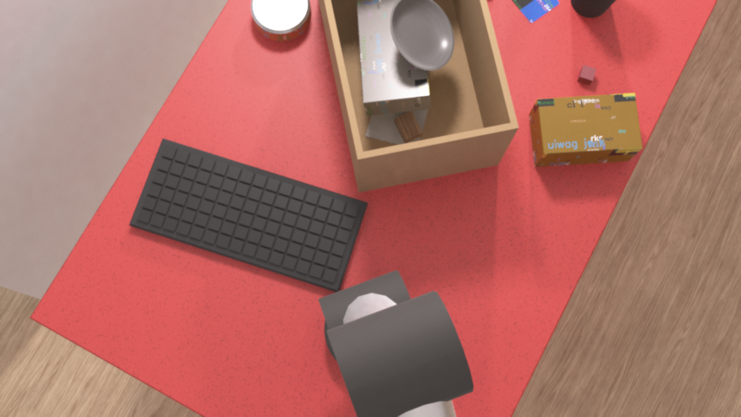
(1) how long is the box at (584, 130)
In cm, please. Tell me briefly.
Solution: About 14.3 cm.
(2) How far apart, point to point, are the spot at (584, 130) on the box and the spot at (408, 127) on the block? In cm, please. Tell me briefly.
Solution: 23.9 cm or so.
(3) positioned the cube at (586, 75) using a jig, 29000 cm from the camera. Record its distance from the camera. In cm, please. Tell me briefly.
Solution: That 29000 cm doesn't fit this picture. I'd estimate 125.5 cm.
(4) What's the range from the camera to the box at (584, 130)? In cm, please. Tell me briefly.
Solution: Somewhere near 118.7 cm.
